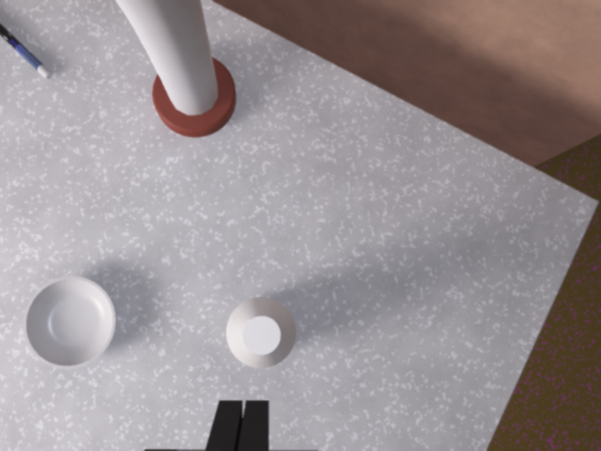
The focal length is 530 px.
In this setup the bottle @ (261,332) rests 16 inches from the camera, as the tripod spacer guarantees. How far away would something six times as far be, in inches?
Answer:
96 inches
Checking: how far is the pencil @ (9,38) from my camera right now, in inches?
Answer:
about 21.8 inches
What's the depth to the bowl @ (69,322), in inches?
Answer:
about 20.5 inches
